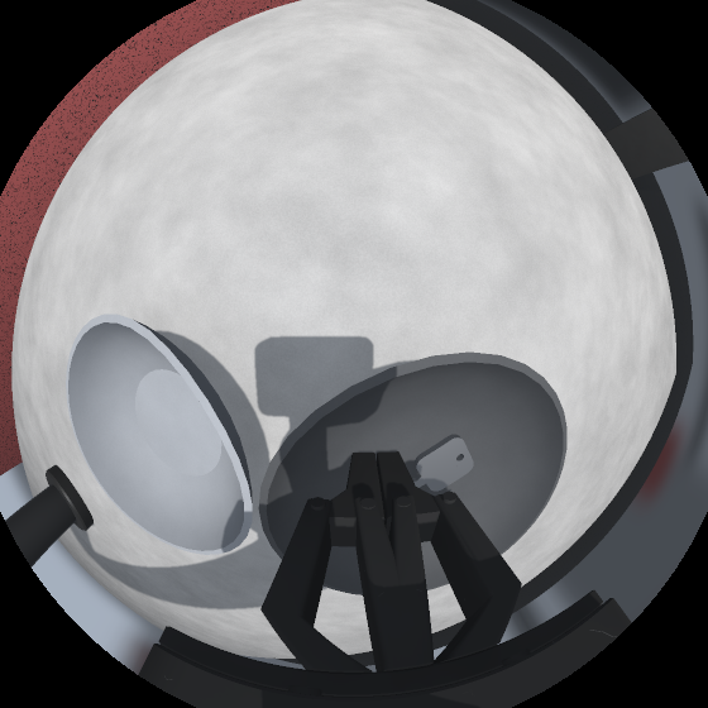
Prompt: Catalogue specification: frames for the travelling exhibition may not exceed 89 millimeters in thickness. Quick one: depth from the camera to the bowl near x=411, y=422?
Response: 98 millimeters

